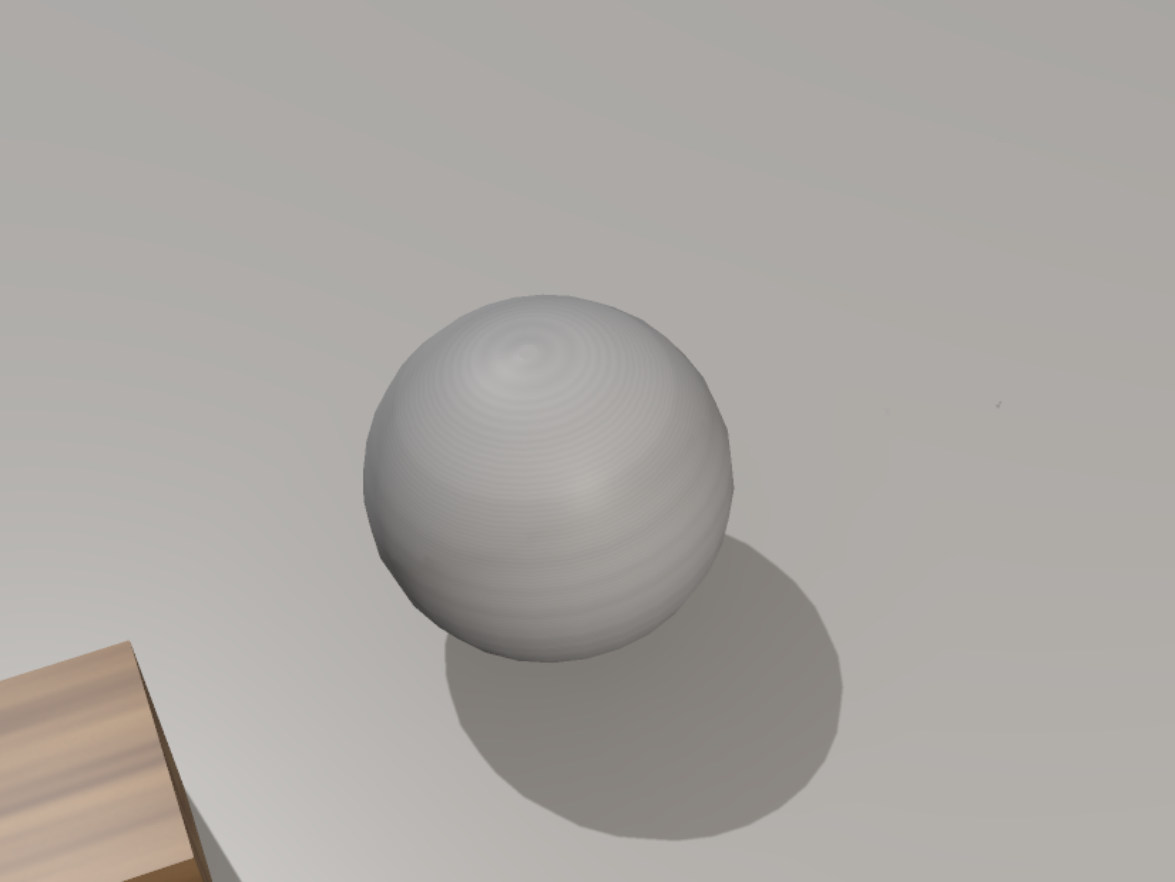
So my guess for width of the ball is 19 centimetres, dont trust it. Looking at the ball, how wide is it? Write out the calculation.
Distance ≈ 42.8 cm
Edges: (363, 478), (732, 478)
Size in pixels = 732 - 363 = 369 px
Focal length ≈ 2840 px
Real size = distance × size in pixels / focal length = 42.8 × 369 / 2840 = 5.6 cm
